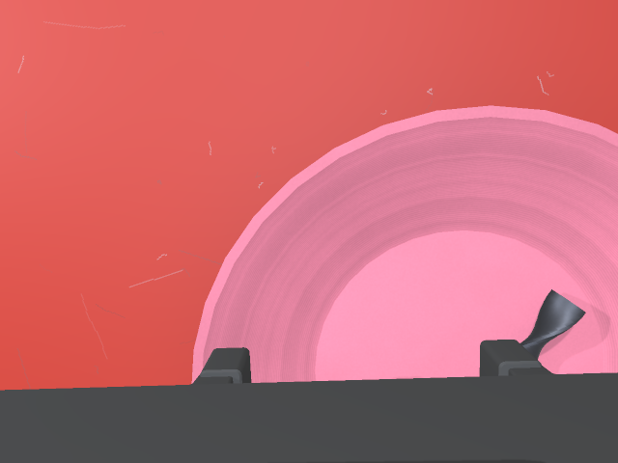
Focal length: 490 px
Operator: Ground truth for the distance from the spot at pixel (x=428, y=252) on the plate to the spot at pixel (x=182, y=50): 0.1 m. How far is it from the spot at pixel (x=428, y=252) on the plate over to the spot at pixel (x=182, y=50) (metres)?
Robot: 0.1 m
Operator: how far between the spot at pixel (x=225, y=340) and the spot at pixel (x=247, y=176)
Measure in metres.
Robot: 0.052 m
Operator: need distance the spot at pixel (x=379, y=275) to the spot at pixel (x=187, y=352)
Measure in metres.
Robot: 0.07 m
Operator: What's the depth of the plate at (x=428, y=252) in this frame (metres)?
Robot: 0.155 m
